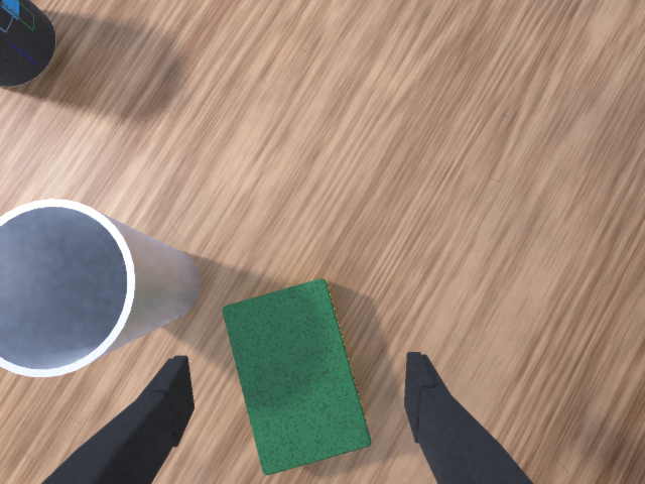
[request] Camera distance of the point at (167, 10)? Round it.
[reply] approximately 29 cm
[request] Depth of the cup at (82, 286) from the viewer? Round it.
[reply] approximately 22 cm
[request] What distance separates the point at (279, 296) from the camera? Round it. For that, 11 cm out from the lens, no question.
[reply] 11 cm
